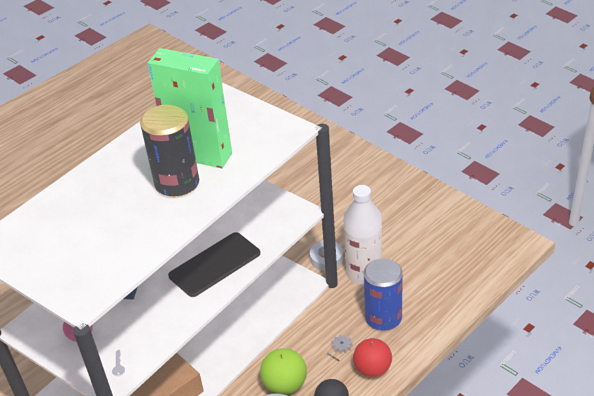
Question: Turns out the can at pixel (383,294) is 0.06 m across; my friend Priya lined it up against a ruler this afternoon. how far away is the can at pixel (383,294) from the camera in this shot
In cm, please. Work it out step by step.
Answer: Physical size ≈ 6.0 cm, as given
Endpoints: (364, 294), (402, 294)
Apparent size = 402 - 364 = 38 px
Focal length ≈ 990 px
Depth = focal length · physical size / apparent size = 990 · 6.0 / 38 = 156.3 cm
